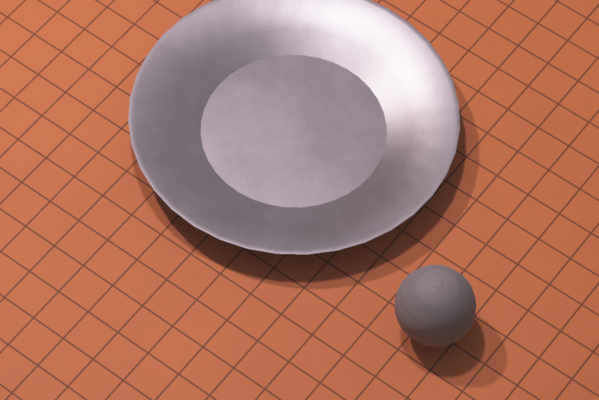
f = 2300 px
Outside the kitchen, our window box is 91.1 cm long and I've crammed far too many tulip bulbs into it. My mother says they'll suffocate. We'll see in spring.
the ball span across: 4.2 cm
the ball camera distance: 118.5 cm
